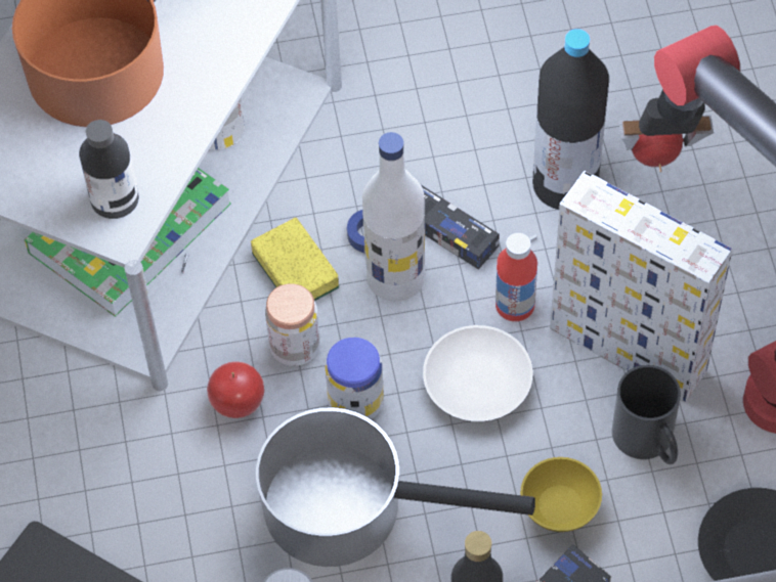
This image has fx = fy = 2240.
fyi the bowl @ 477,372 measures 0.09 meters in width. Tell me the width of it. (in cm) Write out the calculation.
True size ≈ 9.0 cm (your figure)
Answer: 9.0 cm
